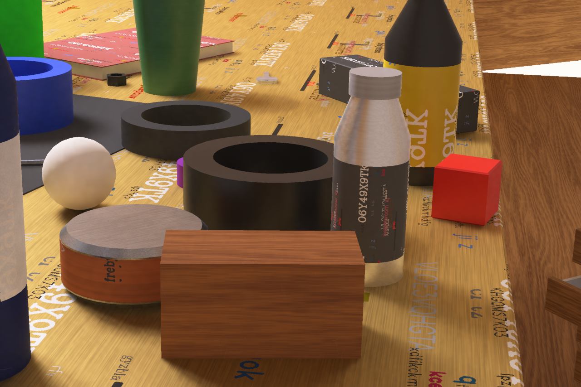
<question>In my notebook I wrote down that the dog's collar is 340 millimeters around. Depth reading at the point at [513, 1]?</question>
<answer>Roughly 5289 millimeters.</answer>
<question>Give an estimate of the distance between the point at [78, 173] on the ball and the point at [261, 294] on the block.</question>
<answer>Estimated: 240 millimeters.</answer>
